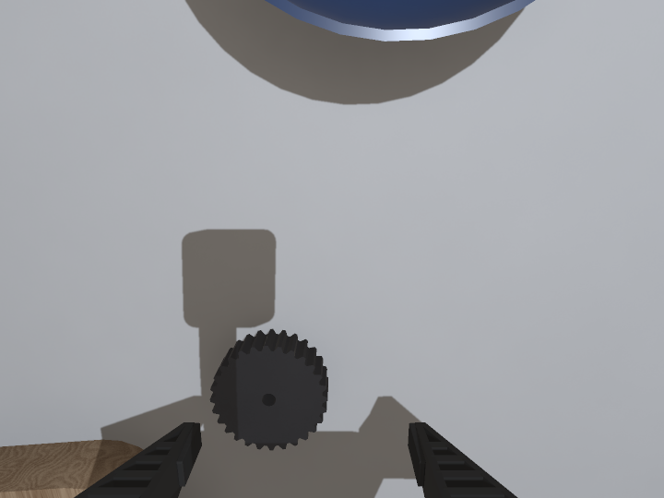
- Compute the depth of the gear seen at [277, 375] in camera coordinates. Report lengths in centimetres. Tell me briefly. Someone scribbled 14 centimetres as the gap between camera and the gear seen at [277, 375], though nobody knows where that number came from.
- Estimated at 18.6 centimetres.
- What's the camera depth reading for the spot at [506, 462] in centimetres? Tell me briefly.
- 21.6 centimetres from the camera.
